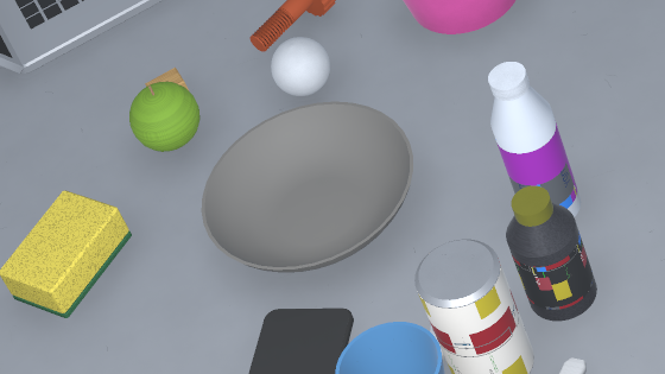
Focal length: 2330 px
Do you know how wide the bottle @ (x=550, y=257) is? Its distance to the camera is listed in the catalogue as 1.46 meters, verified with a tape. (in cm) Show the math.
Distance = 146.0 cm (from the question)
Endpoints: (515, 263), (581, 242)
Span in the image = sqrt((581 - 515)^2 + (263 - 242)^2) = 69 px
Physical span = distance * span in the image / focal length = 146.0 * 69 / 2330 = 4.3 cm
